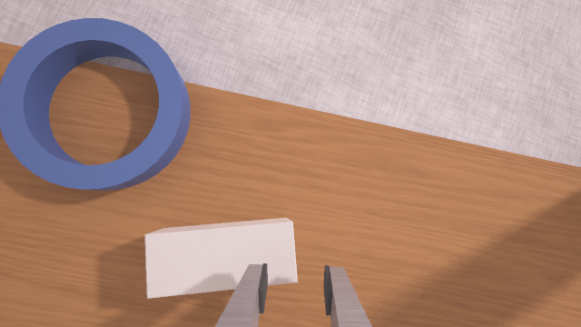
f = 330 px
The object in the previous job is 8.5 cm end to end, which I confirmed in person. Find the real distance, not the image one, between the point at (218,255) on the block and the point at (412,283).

about 13.7 cm

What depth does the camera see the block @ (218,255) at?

about 17.9 cm

